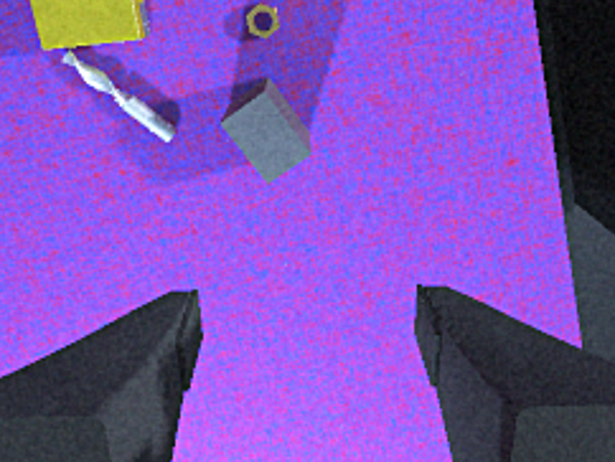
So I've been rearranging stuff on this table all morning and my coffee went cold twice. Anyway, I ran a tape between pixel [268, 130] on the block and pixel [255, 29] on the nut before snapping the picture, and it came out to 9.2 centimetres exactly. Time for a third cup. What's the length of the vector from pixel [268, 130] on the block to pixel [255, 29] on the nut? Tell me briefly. 9.2 centimetres
